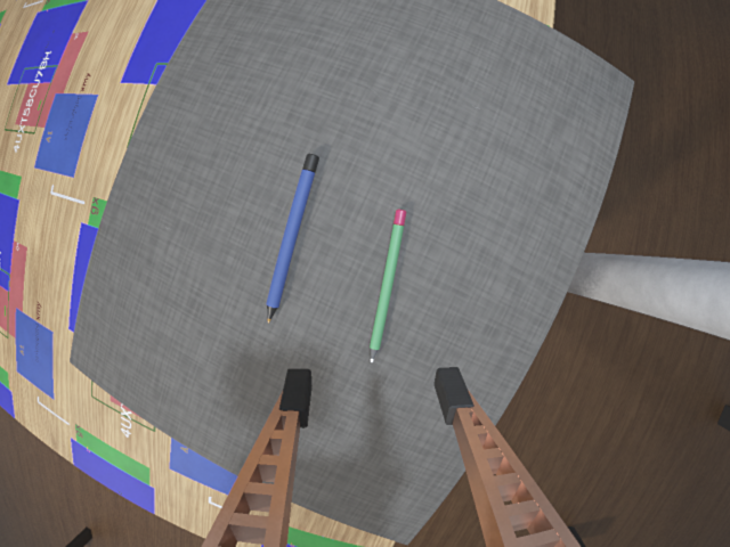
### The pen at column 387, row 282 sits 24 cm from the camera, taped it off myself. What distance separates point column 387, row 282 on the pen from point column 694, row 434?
about 167 cm

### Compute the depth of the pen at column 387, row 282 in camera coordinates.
24 cm

